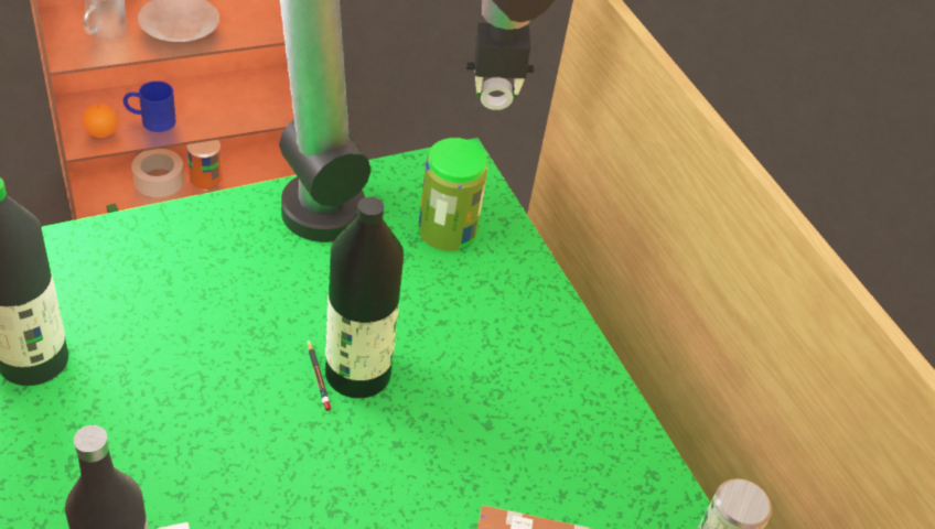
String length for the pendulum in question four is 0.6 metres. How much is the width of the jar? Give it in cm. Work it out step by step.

Distance ≈ 165.3 cm
Endpoints: (422, 189), (482, 199)
Apparent span = sqrt((482 - 422)^2 + (199 - 189)^2) = 61 px
Focal length ≈ 1160 px
True span = distance * apparent span / focal length = 165.3 * 61 / 1160 = 8.7 cm
